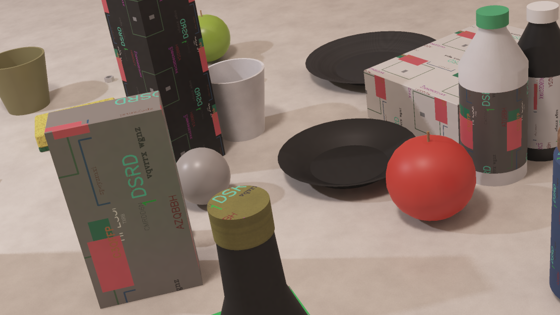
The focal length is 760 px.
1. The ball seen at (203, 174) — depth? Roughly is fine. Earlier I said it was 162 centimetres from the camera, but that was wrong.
Around 78 centimetres.
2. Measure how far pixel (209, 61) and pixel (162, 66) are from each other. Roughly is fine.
Around 38 centimetres.
